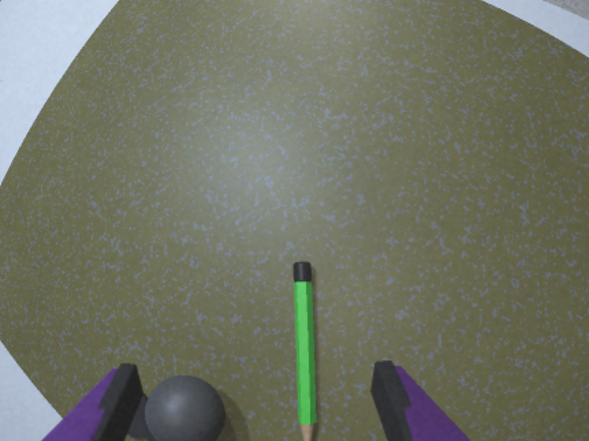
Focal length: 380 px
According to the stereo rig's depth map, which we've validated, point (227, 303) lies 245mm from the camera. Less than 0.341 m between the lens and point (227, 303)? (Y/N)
Y.
